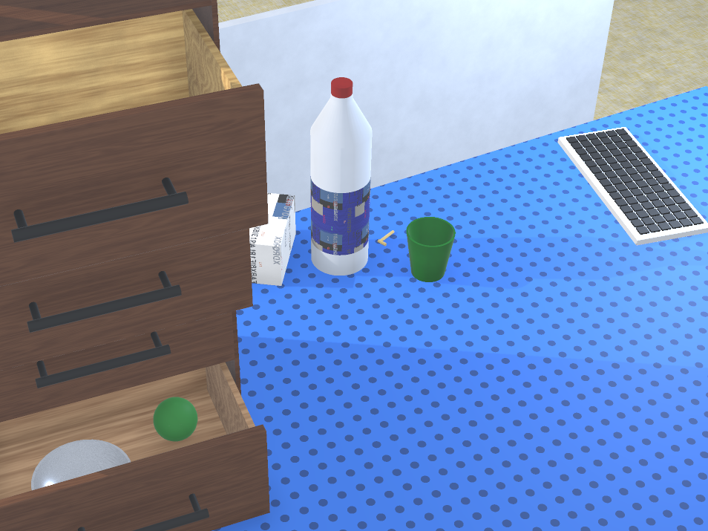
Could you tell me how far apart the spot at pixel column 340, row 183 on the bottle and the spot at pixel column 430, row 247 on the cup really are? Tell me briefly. Somewhere around 16.5 cm.
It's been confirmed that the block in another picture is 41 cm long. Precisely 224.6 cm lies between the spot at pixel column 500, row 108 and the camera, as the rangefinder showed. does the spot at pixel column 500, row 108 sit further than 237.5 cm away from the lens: Nope.
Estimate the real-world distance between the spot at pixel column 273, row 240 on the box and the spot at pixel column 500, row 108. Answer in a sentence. It comes to 80.7 cm.
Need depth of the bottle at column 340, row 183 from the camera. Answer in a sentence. The camera is 154.5 cm from the bottle at column 340, row 183.
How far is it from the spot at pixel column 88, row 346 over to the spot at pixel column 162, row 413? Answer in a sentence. I get 28.1 cm.
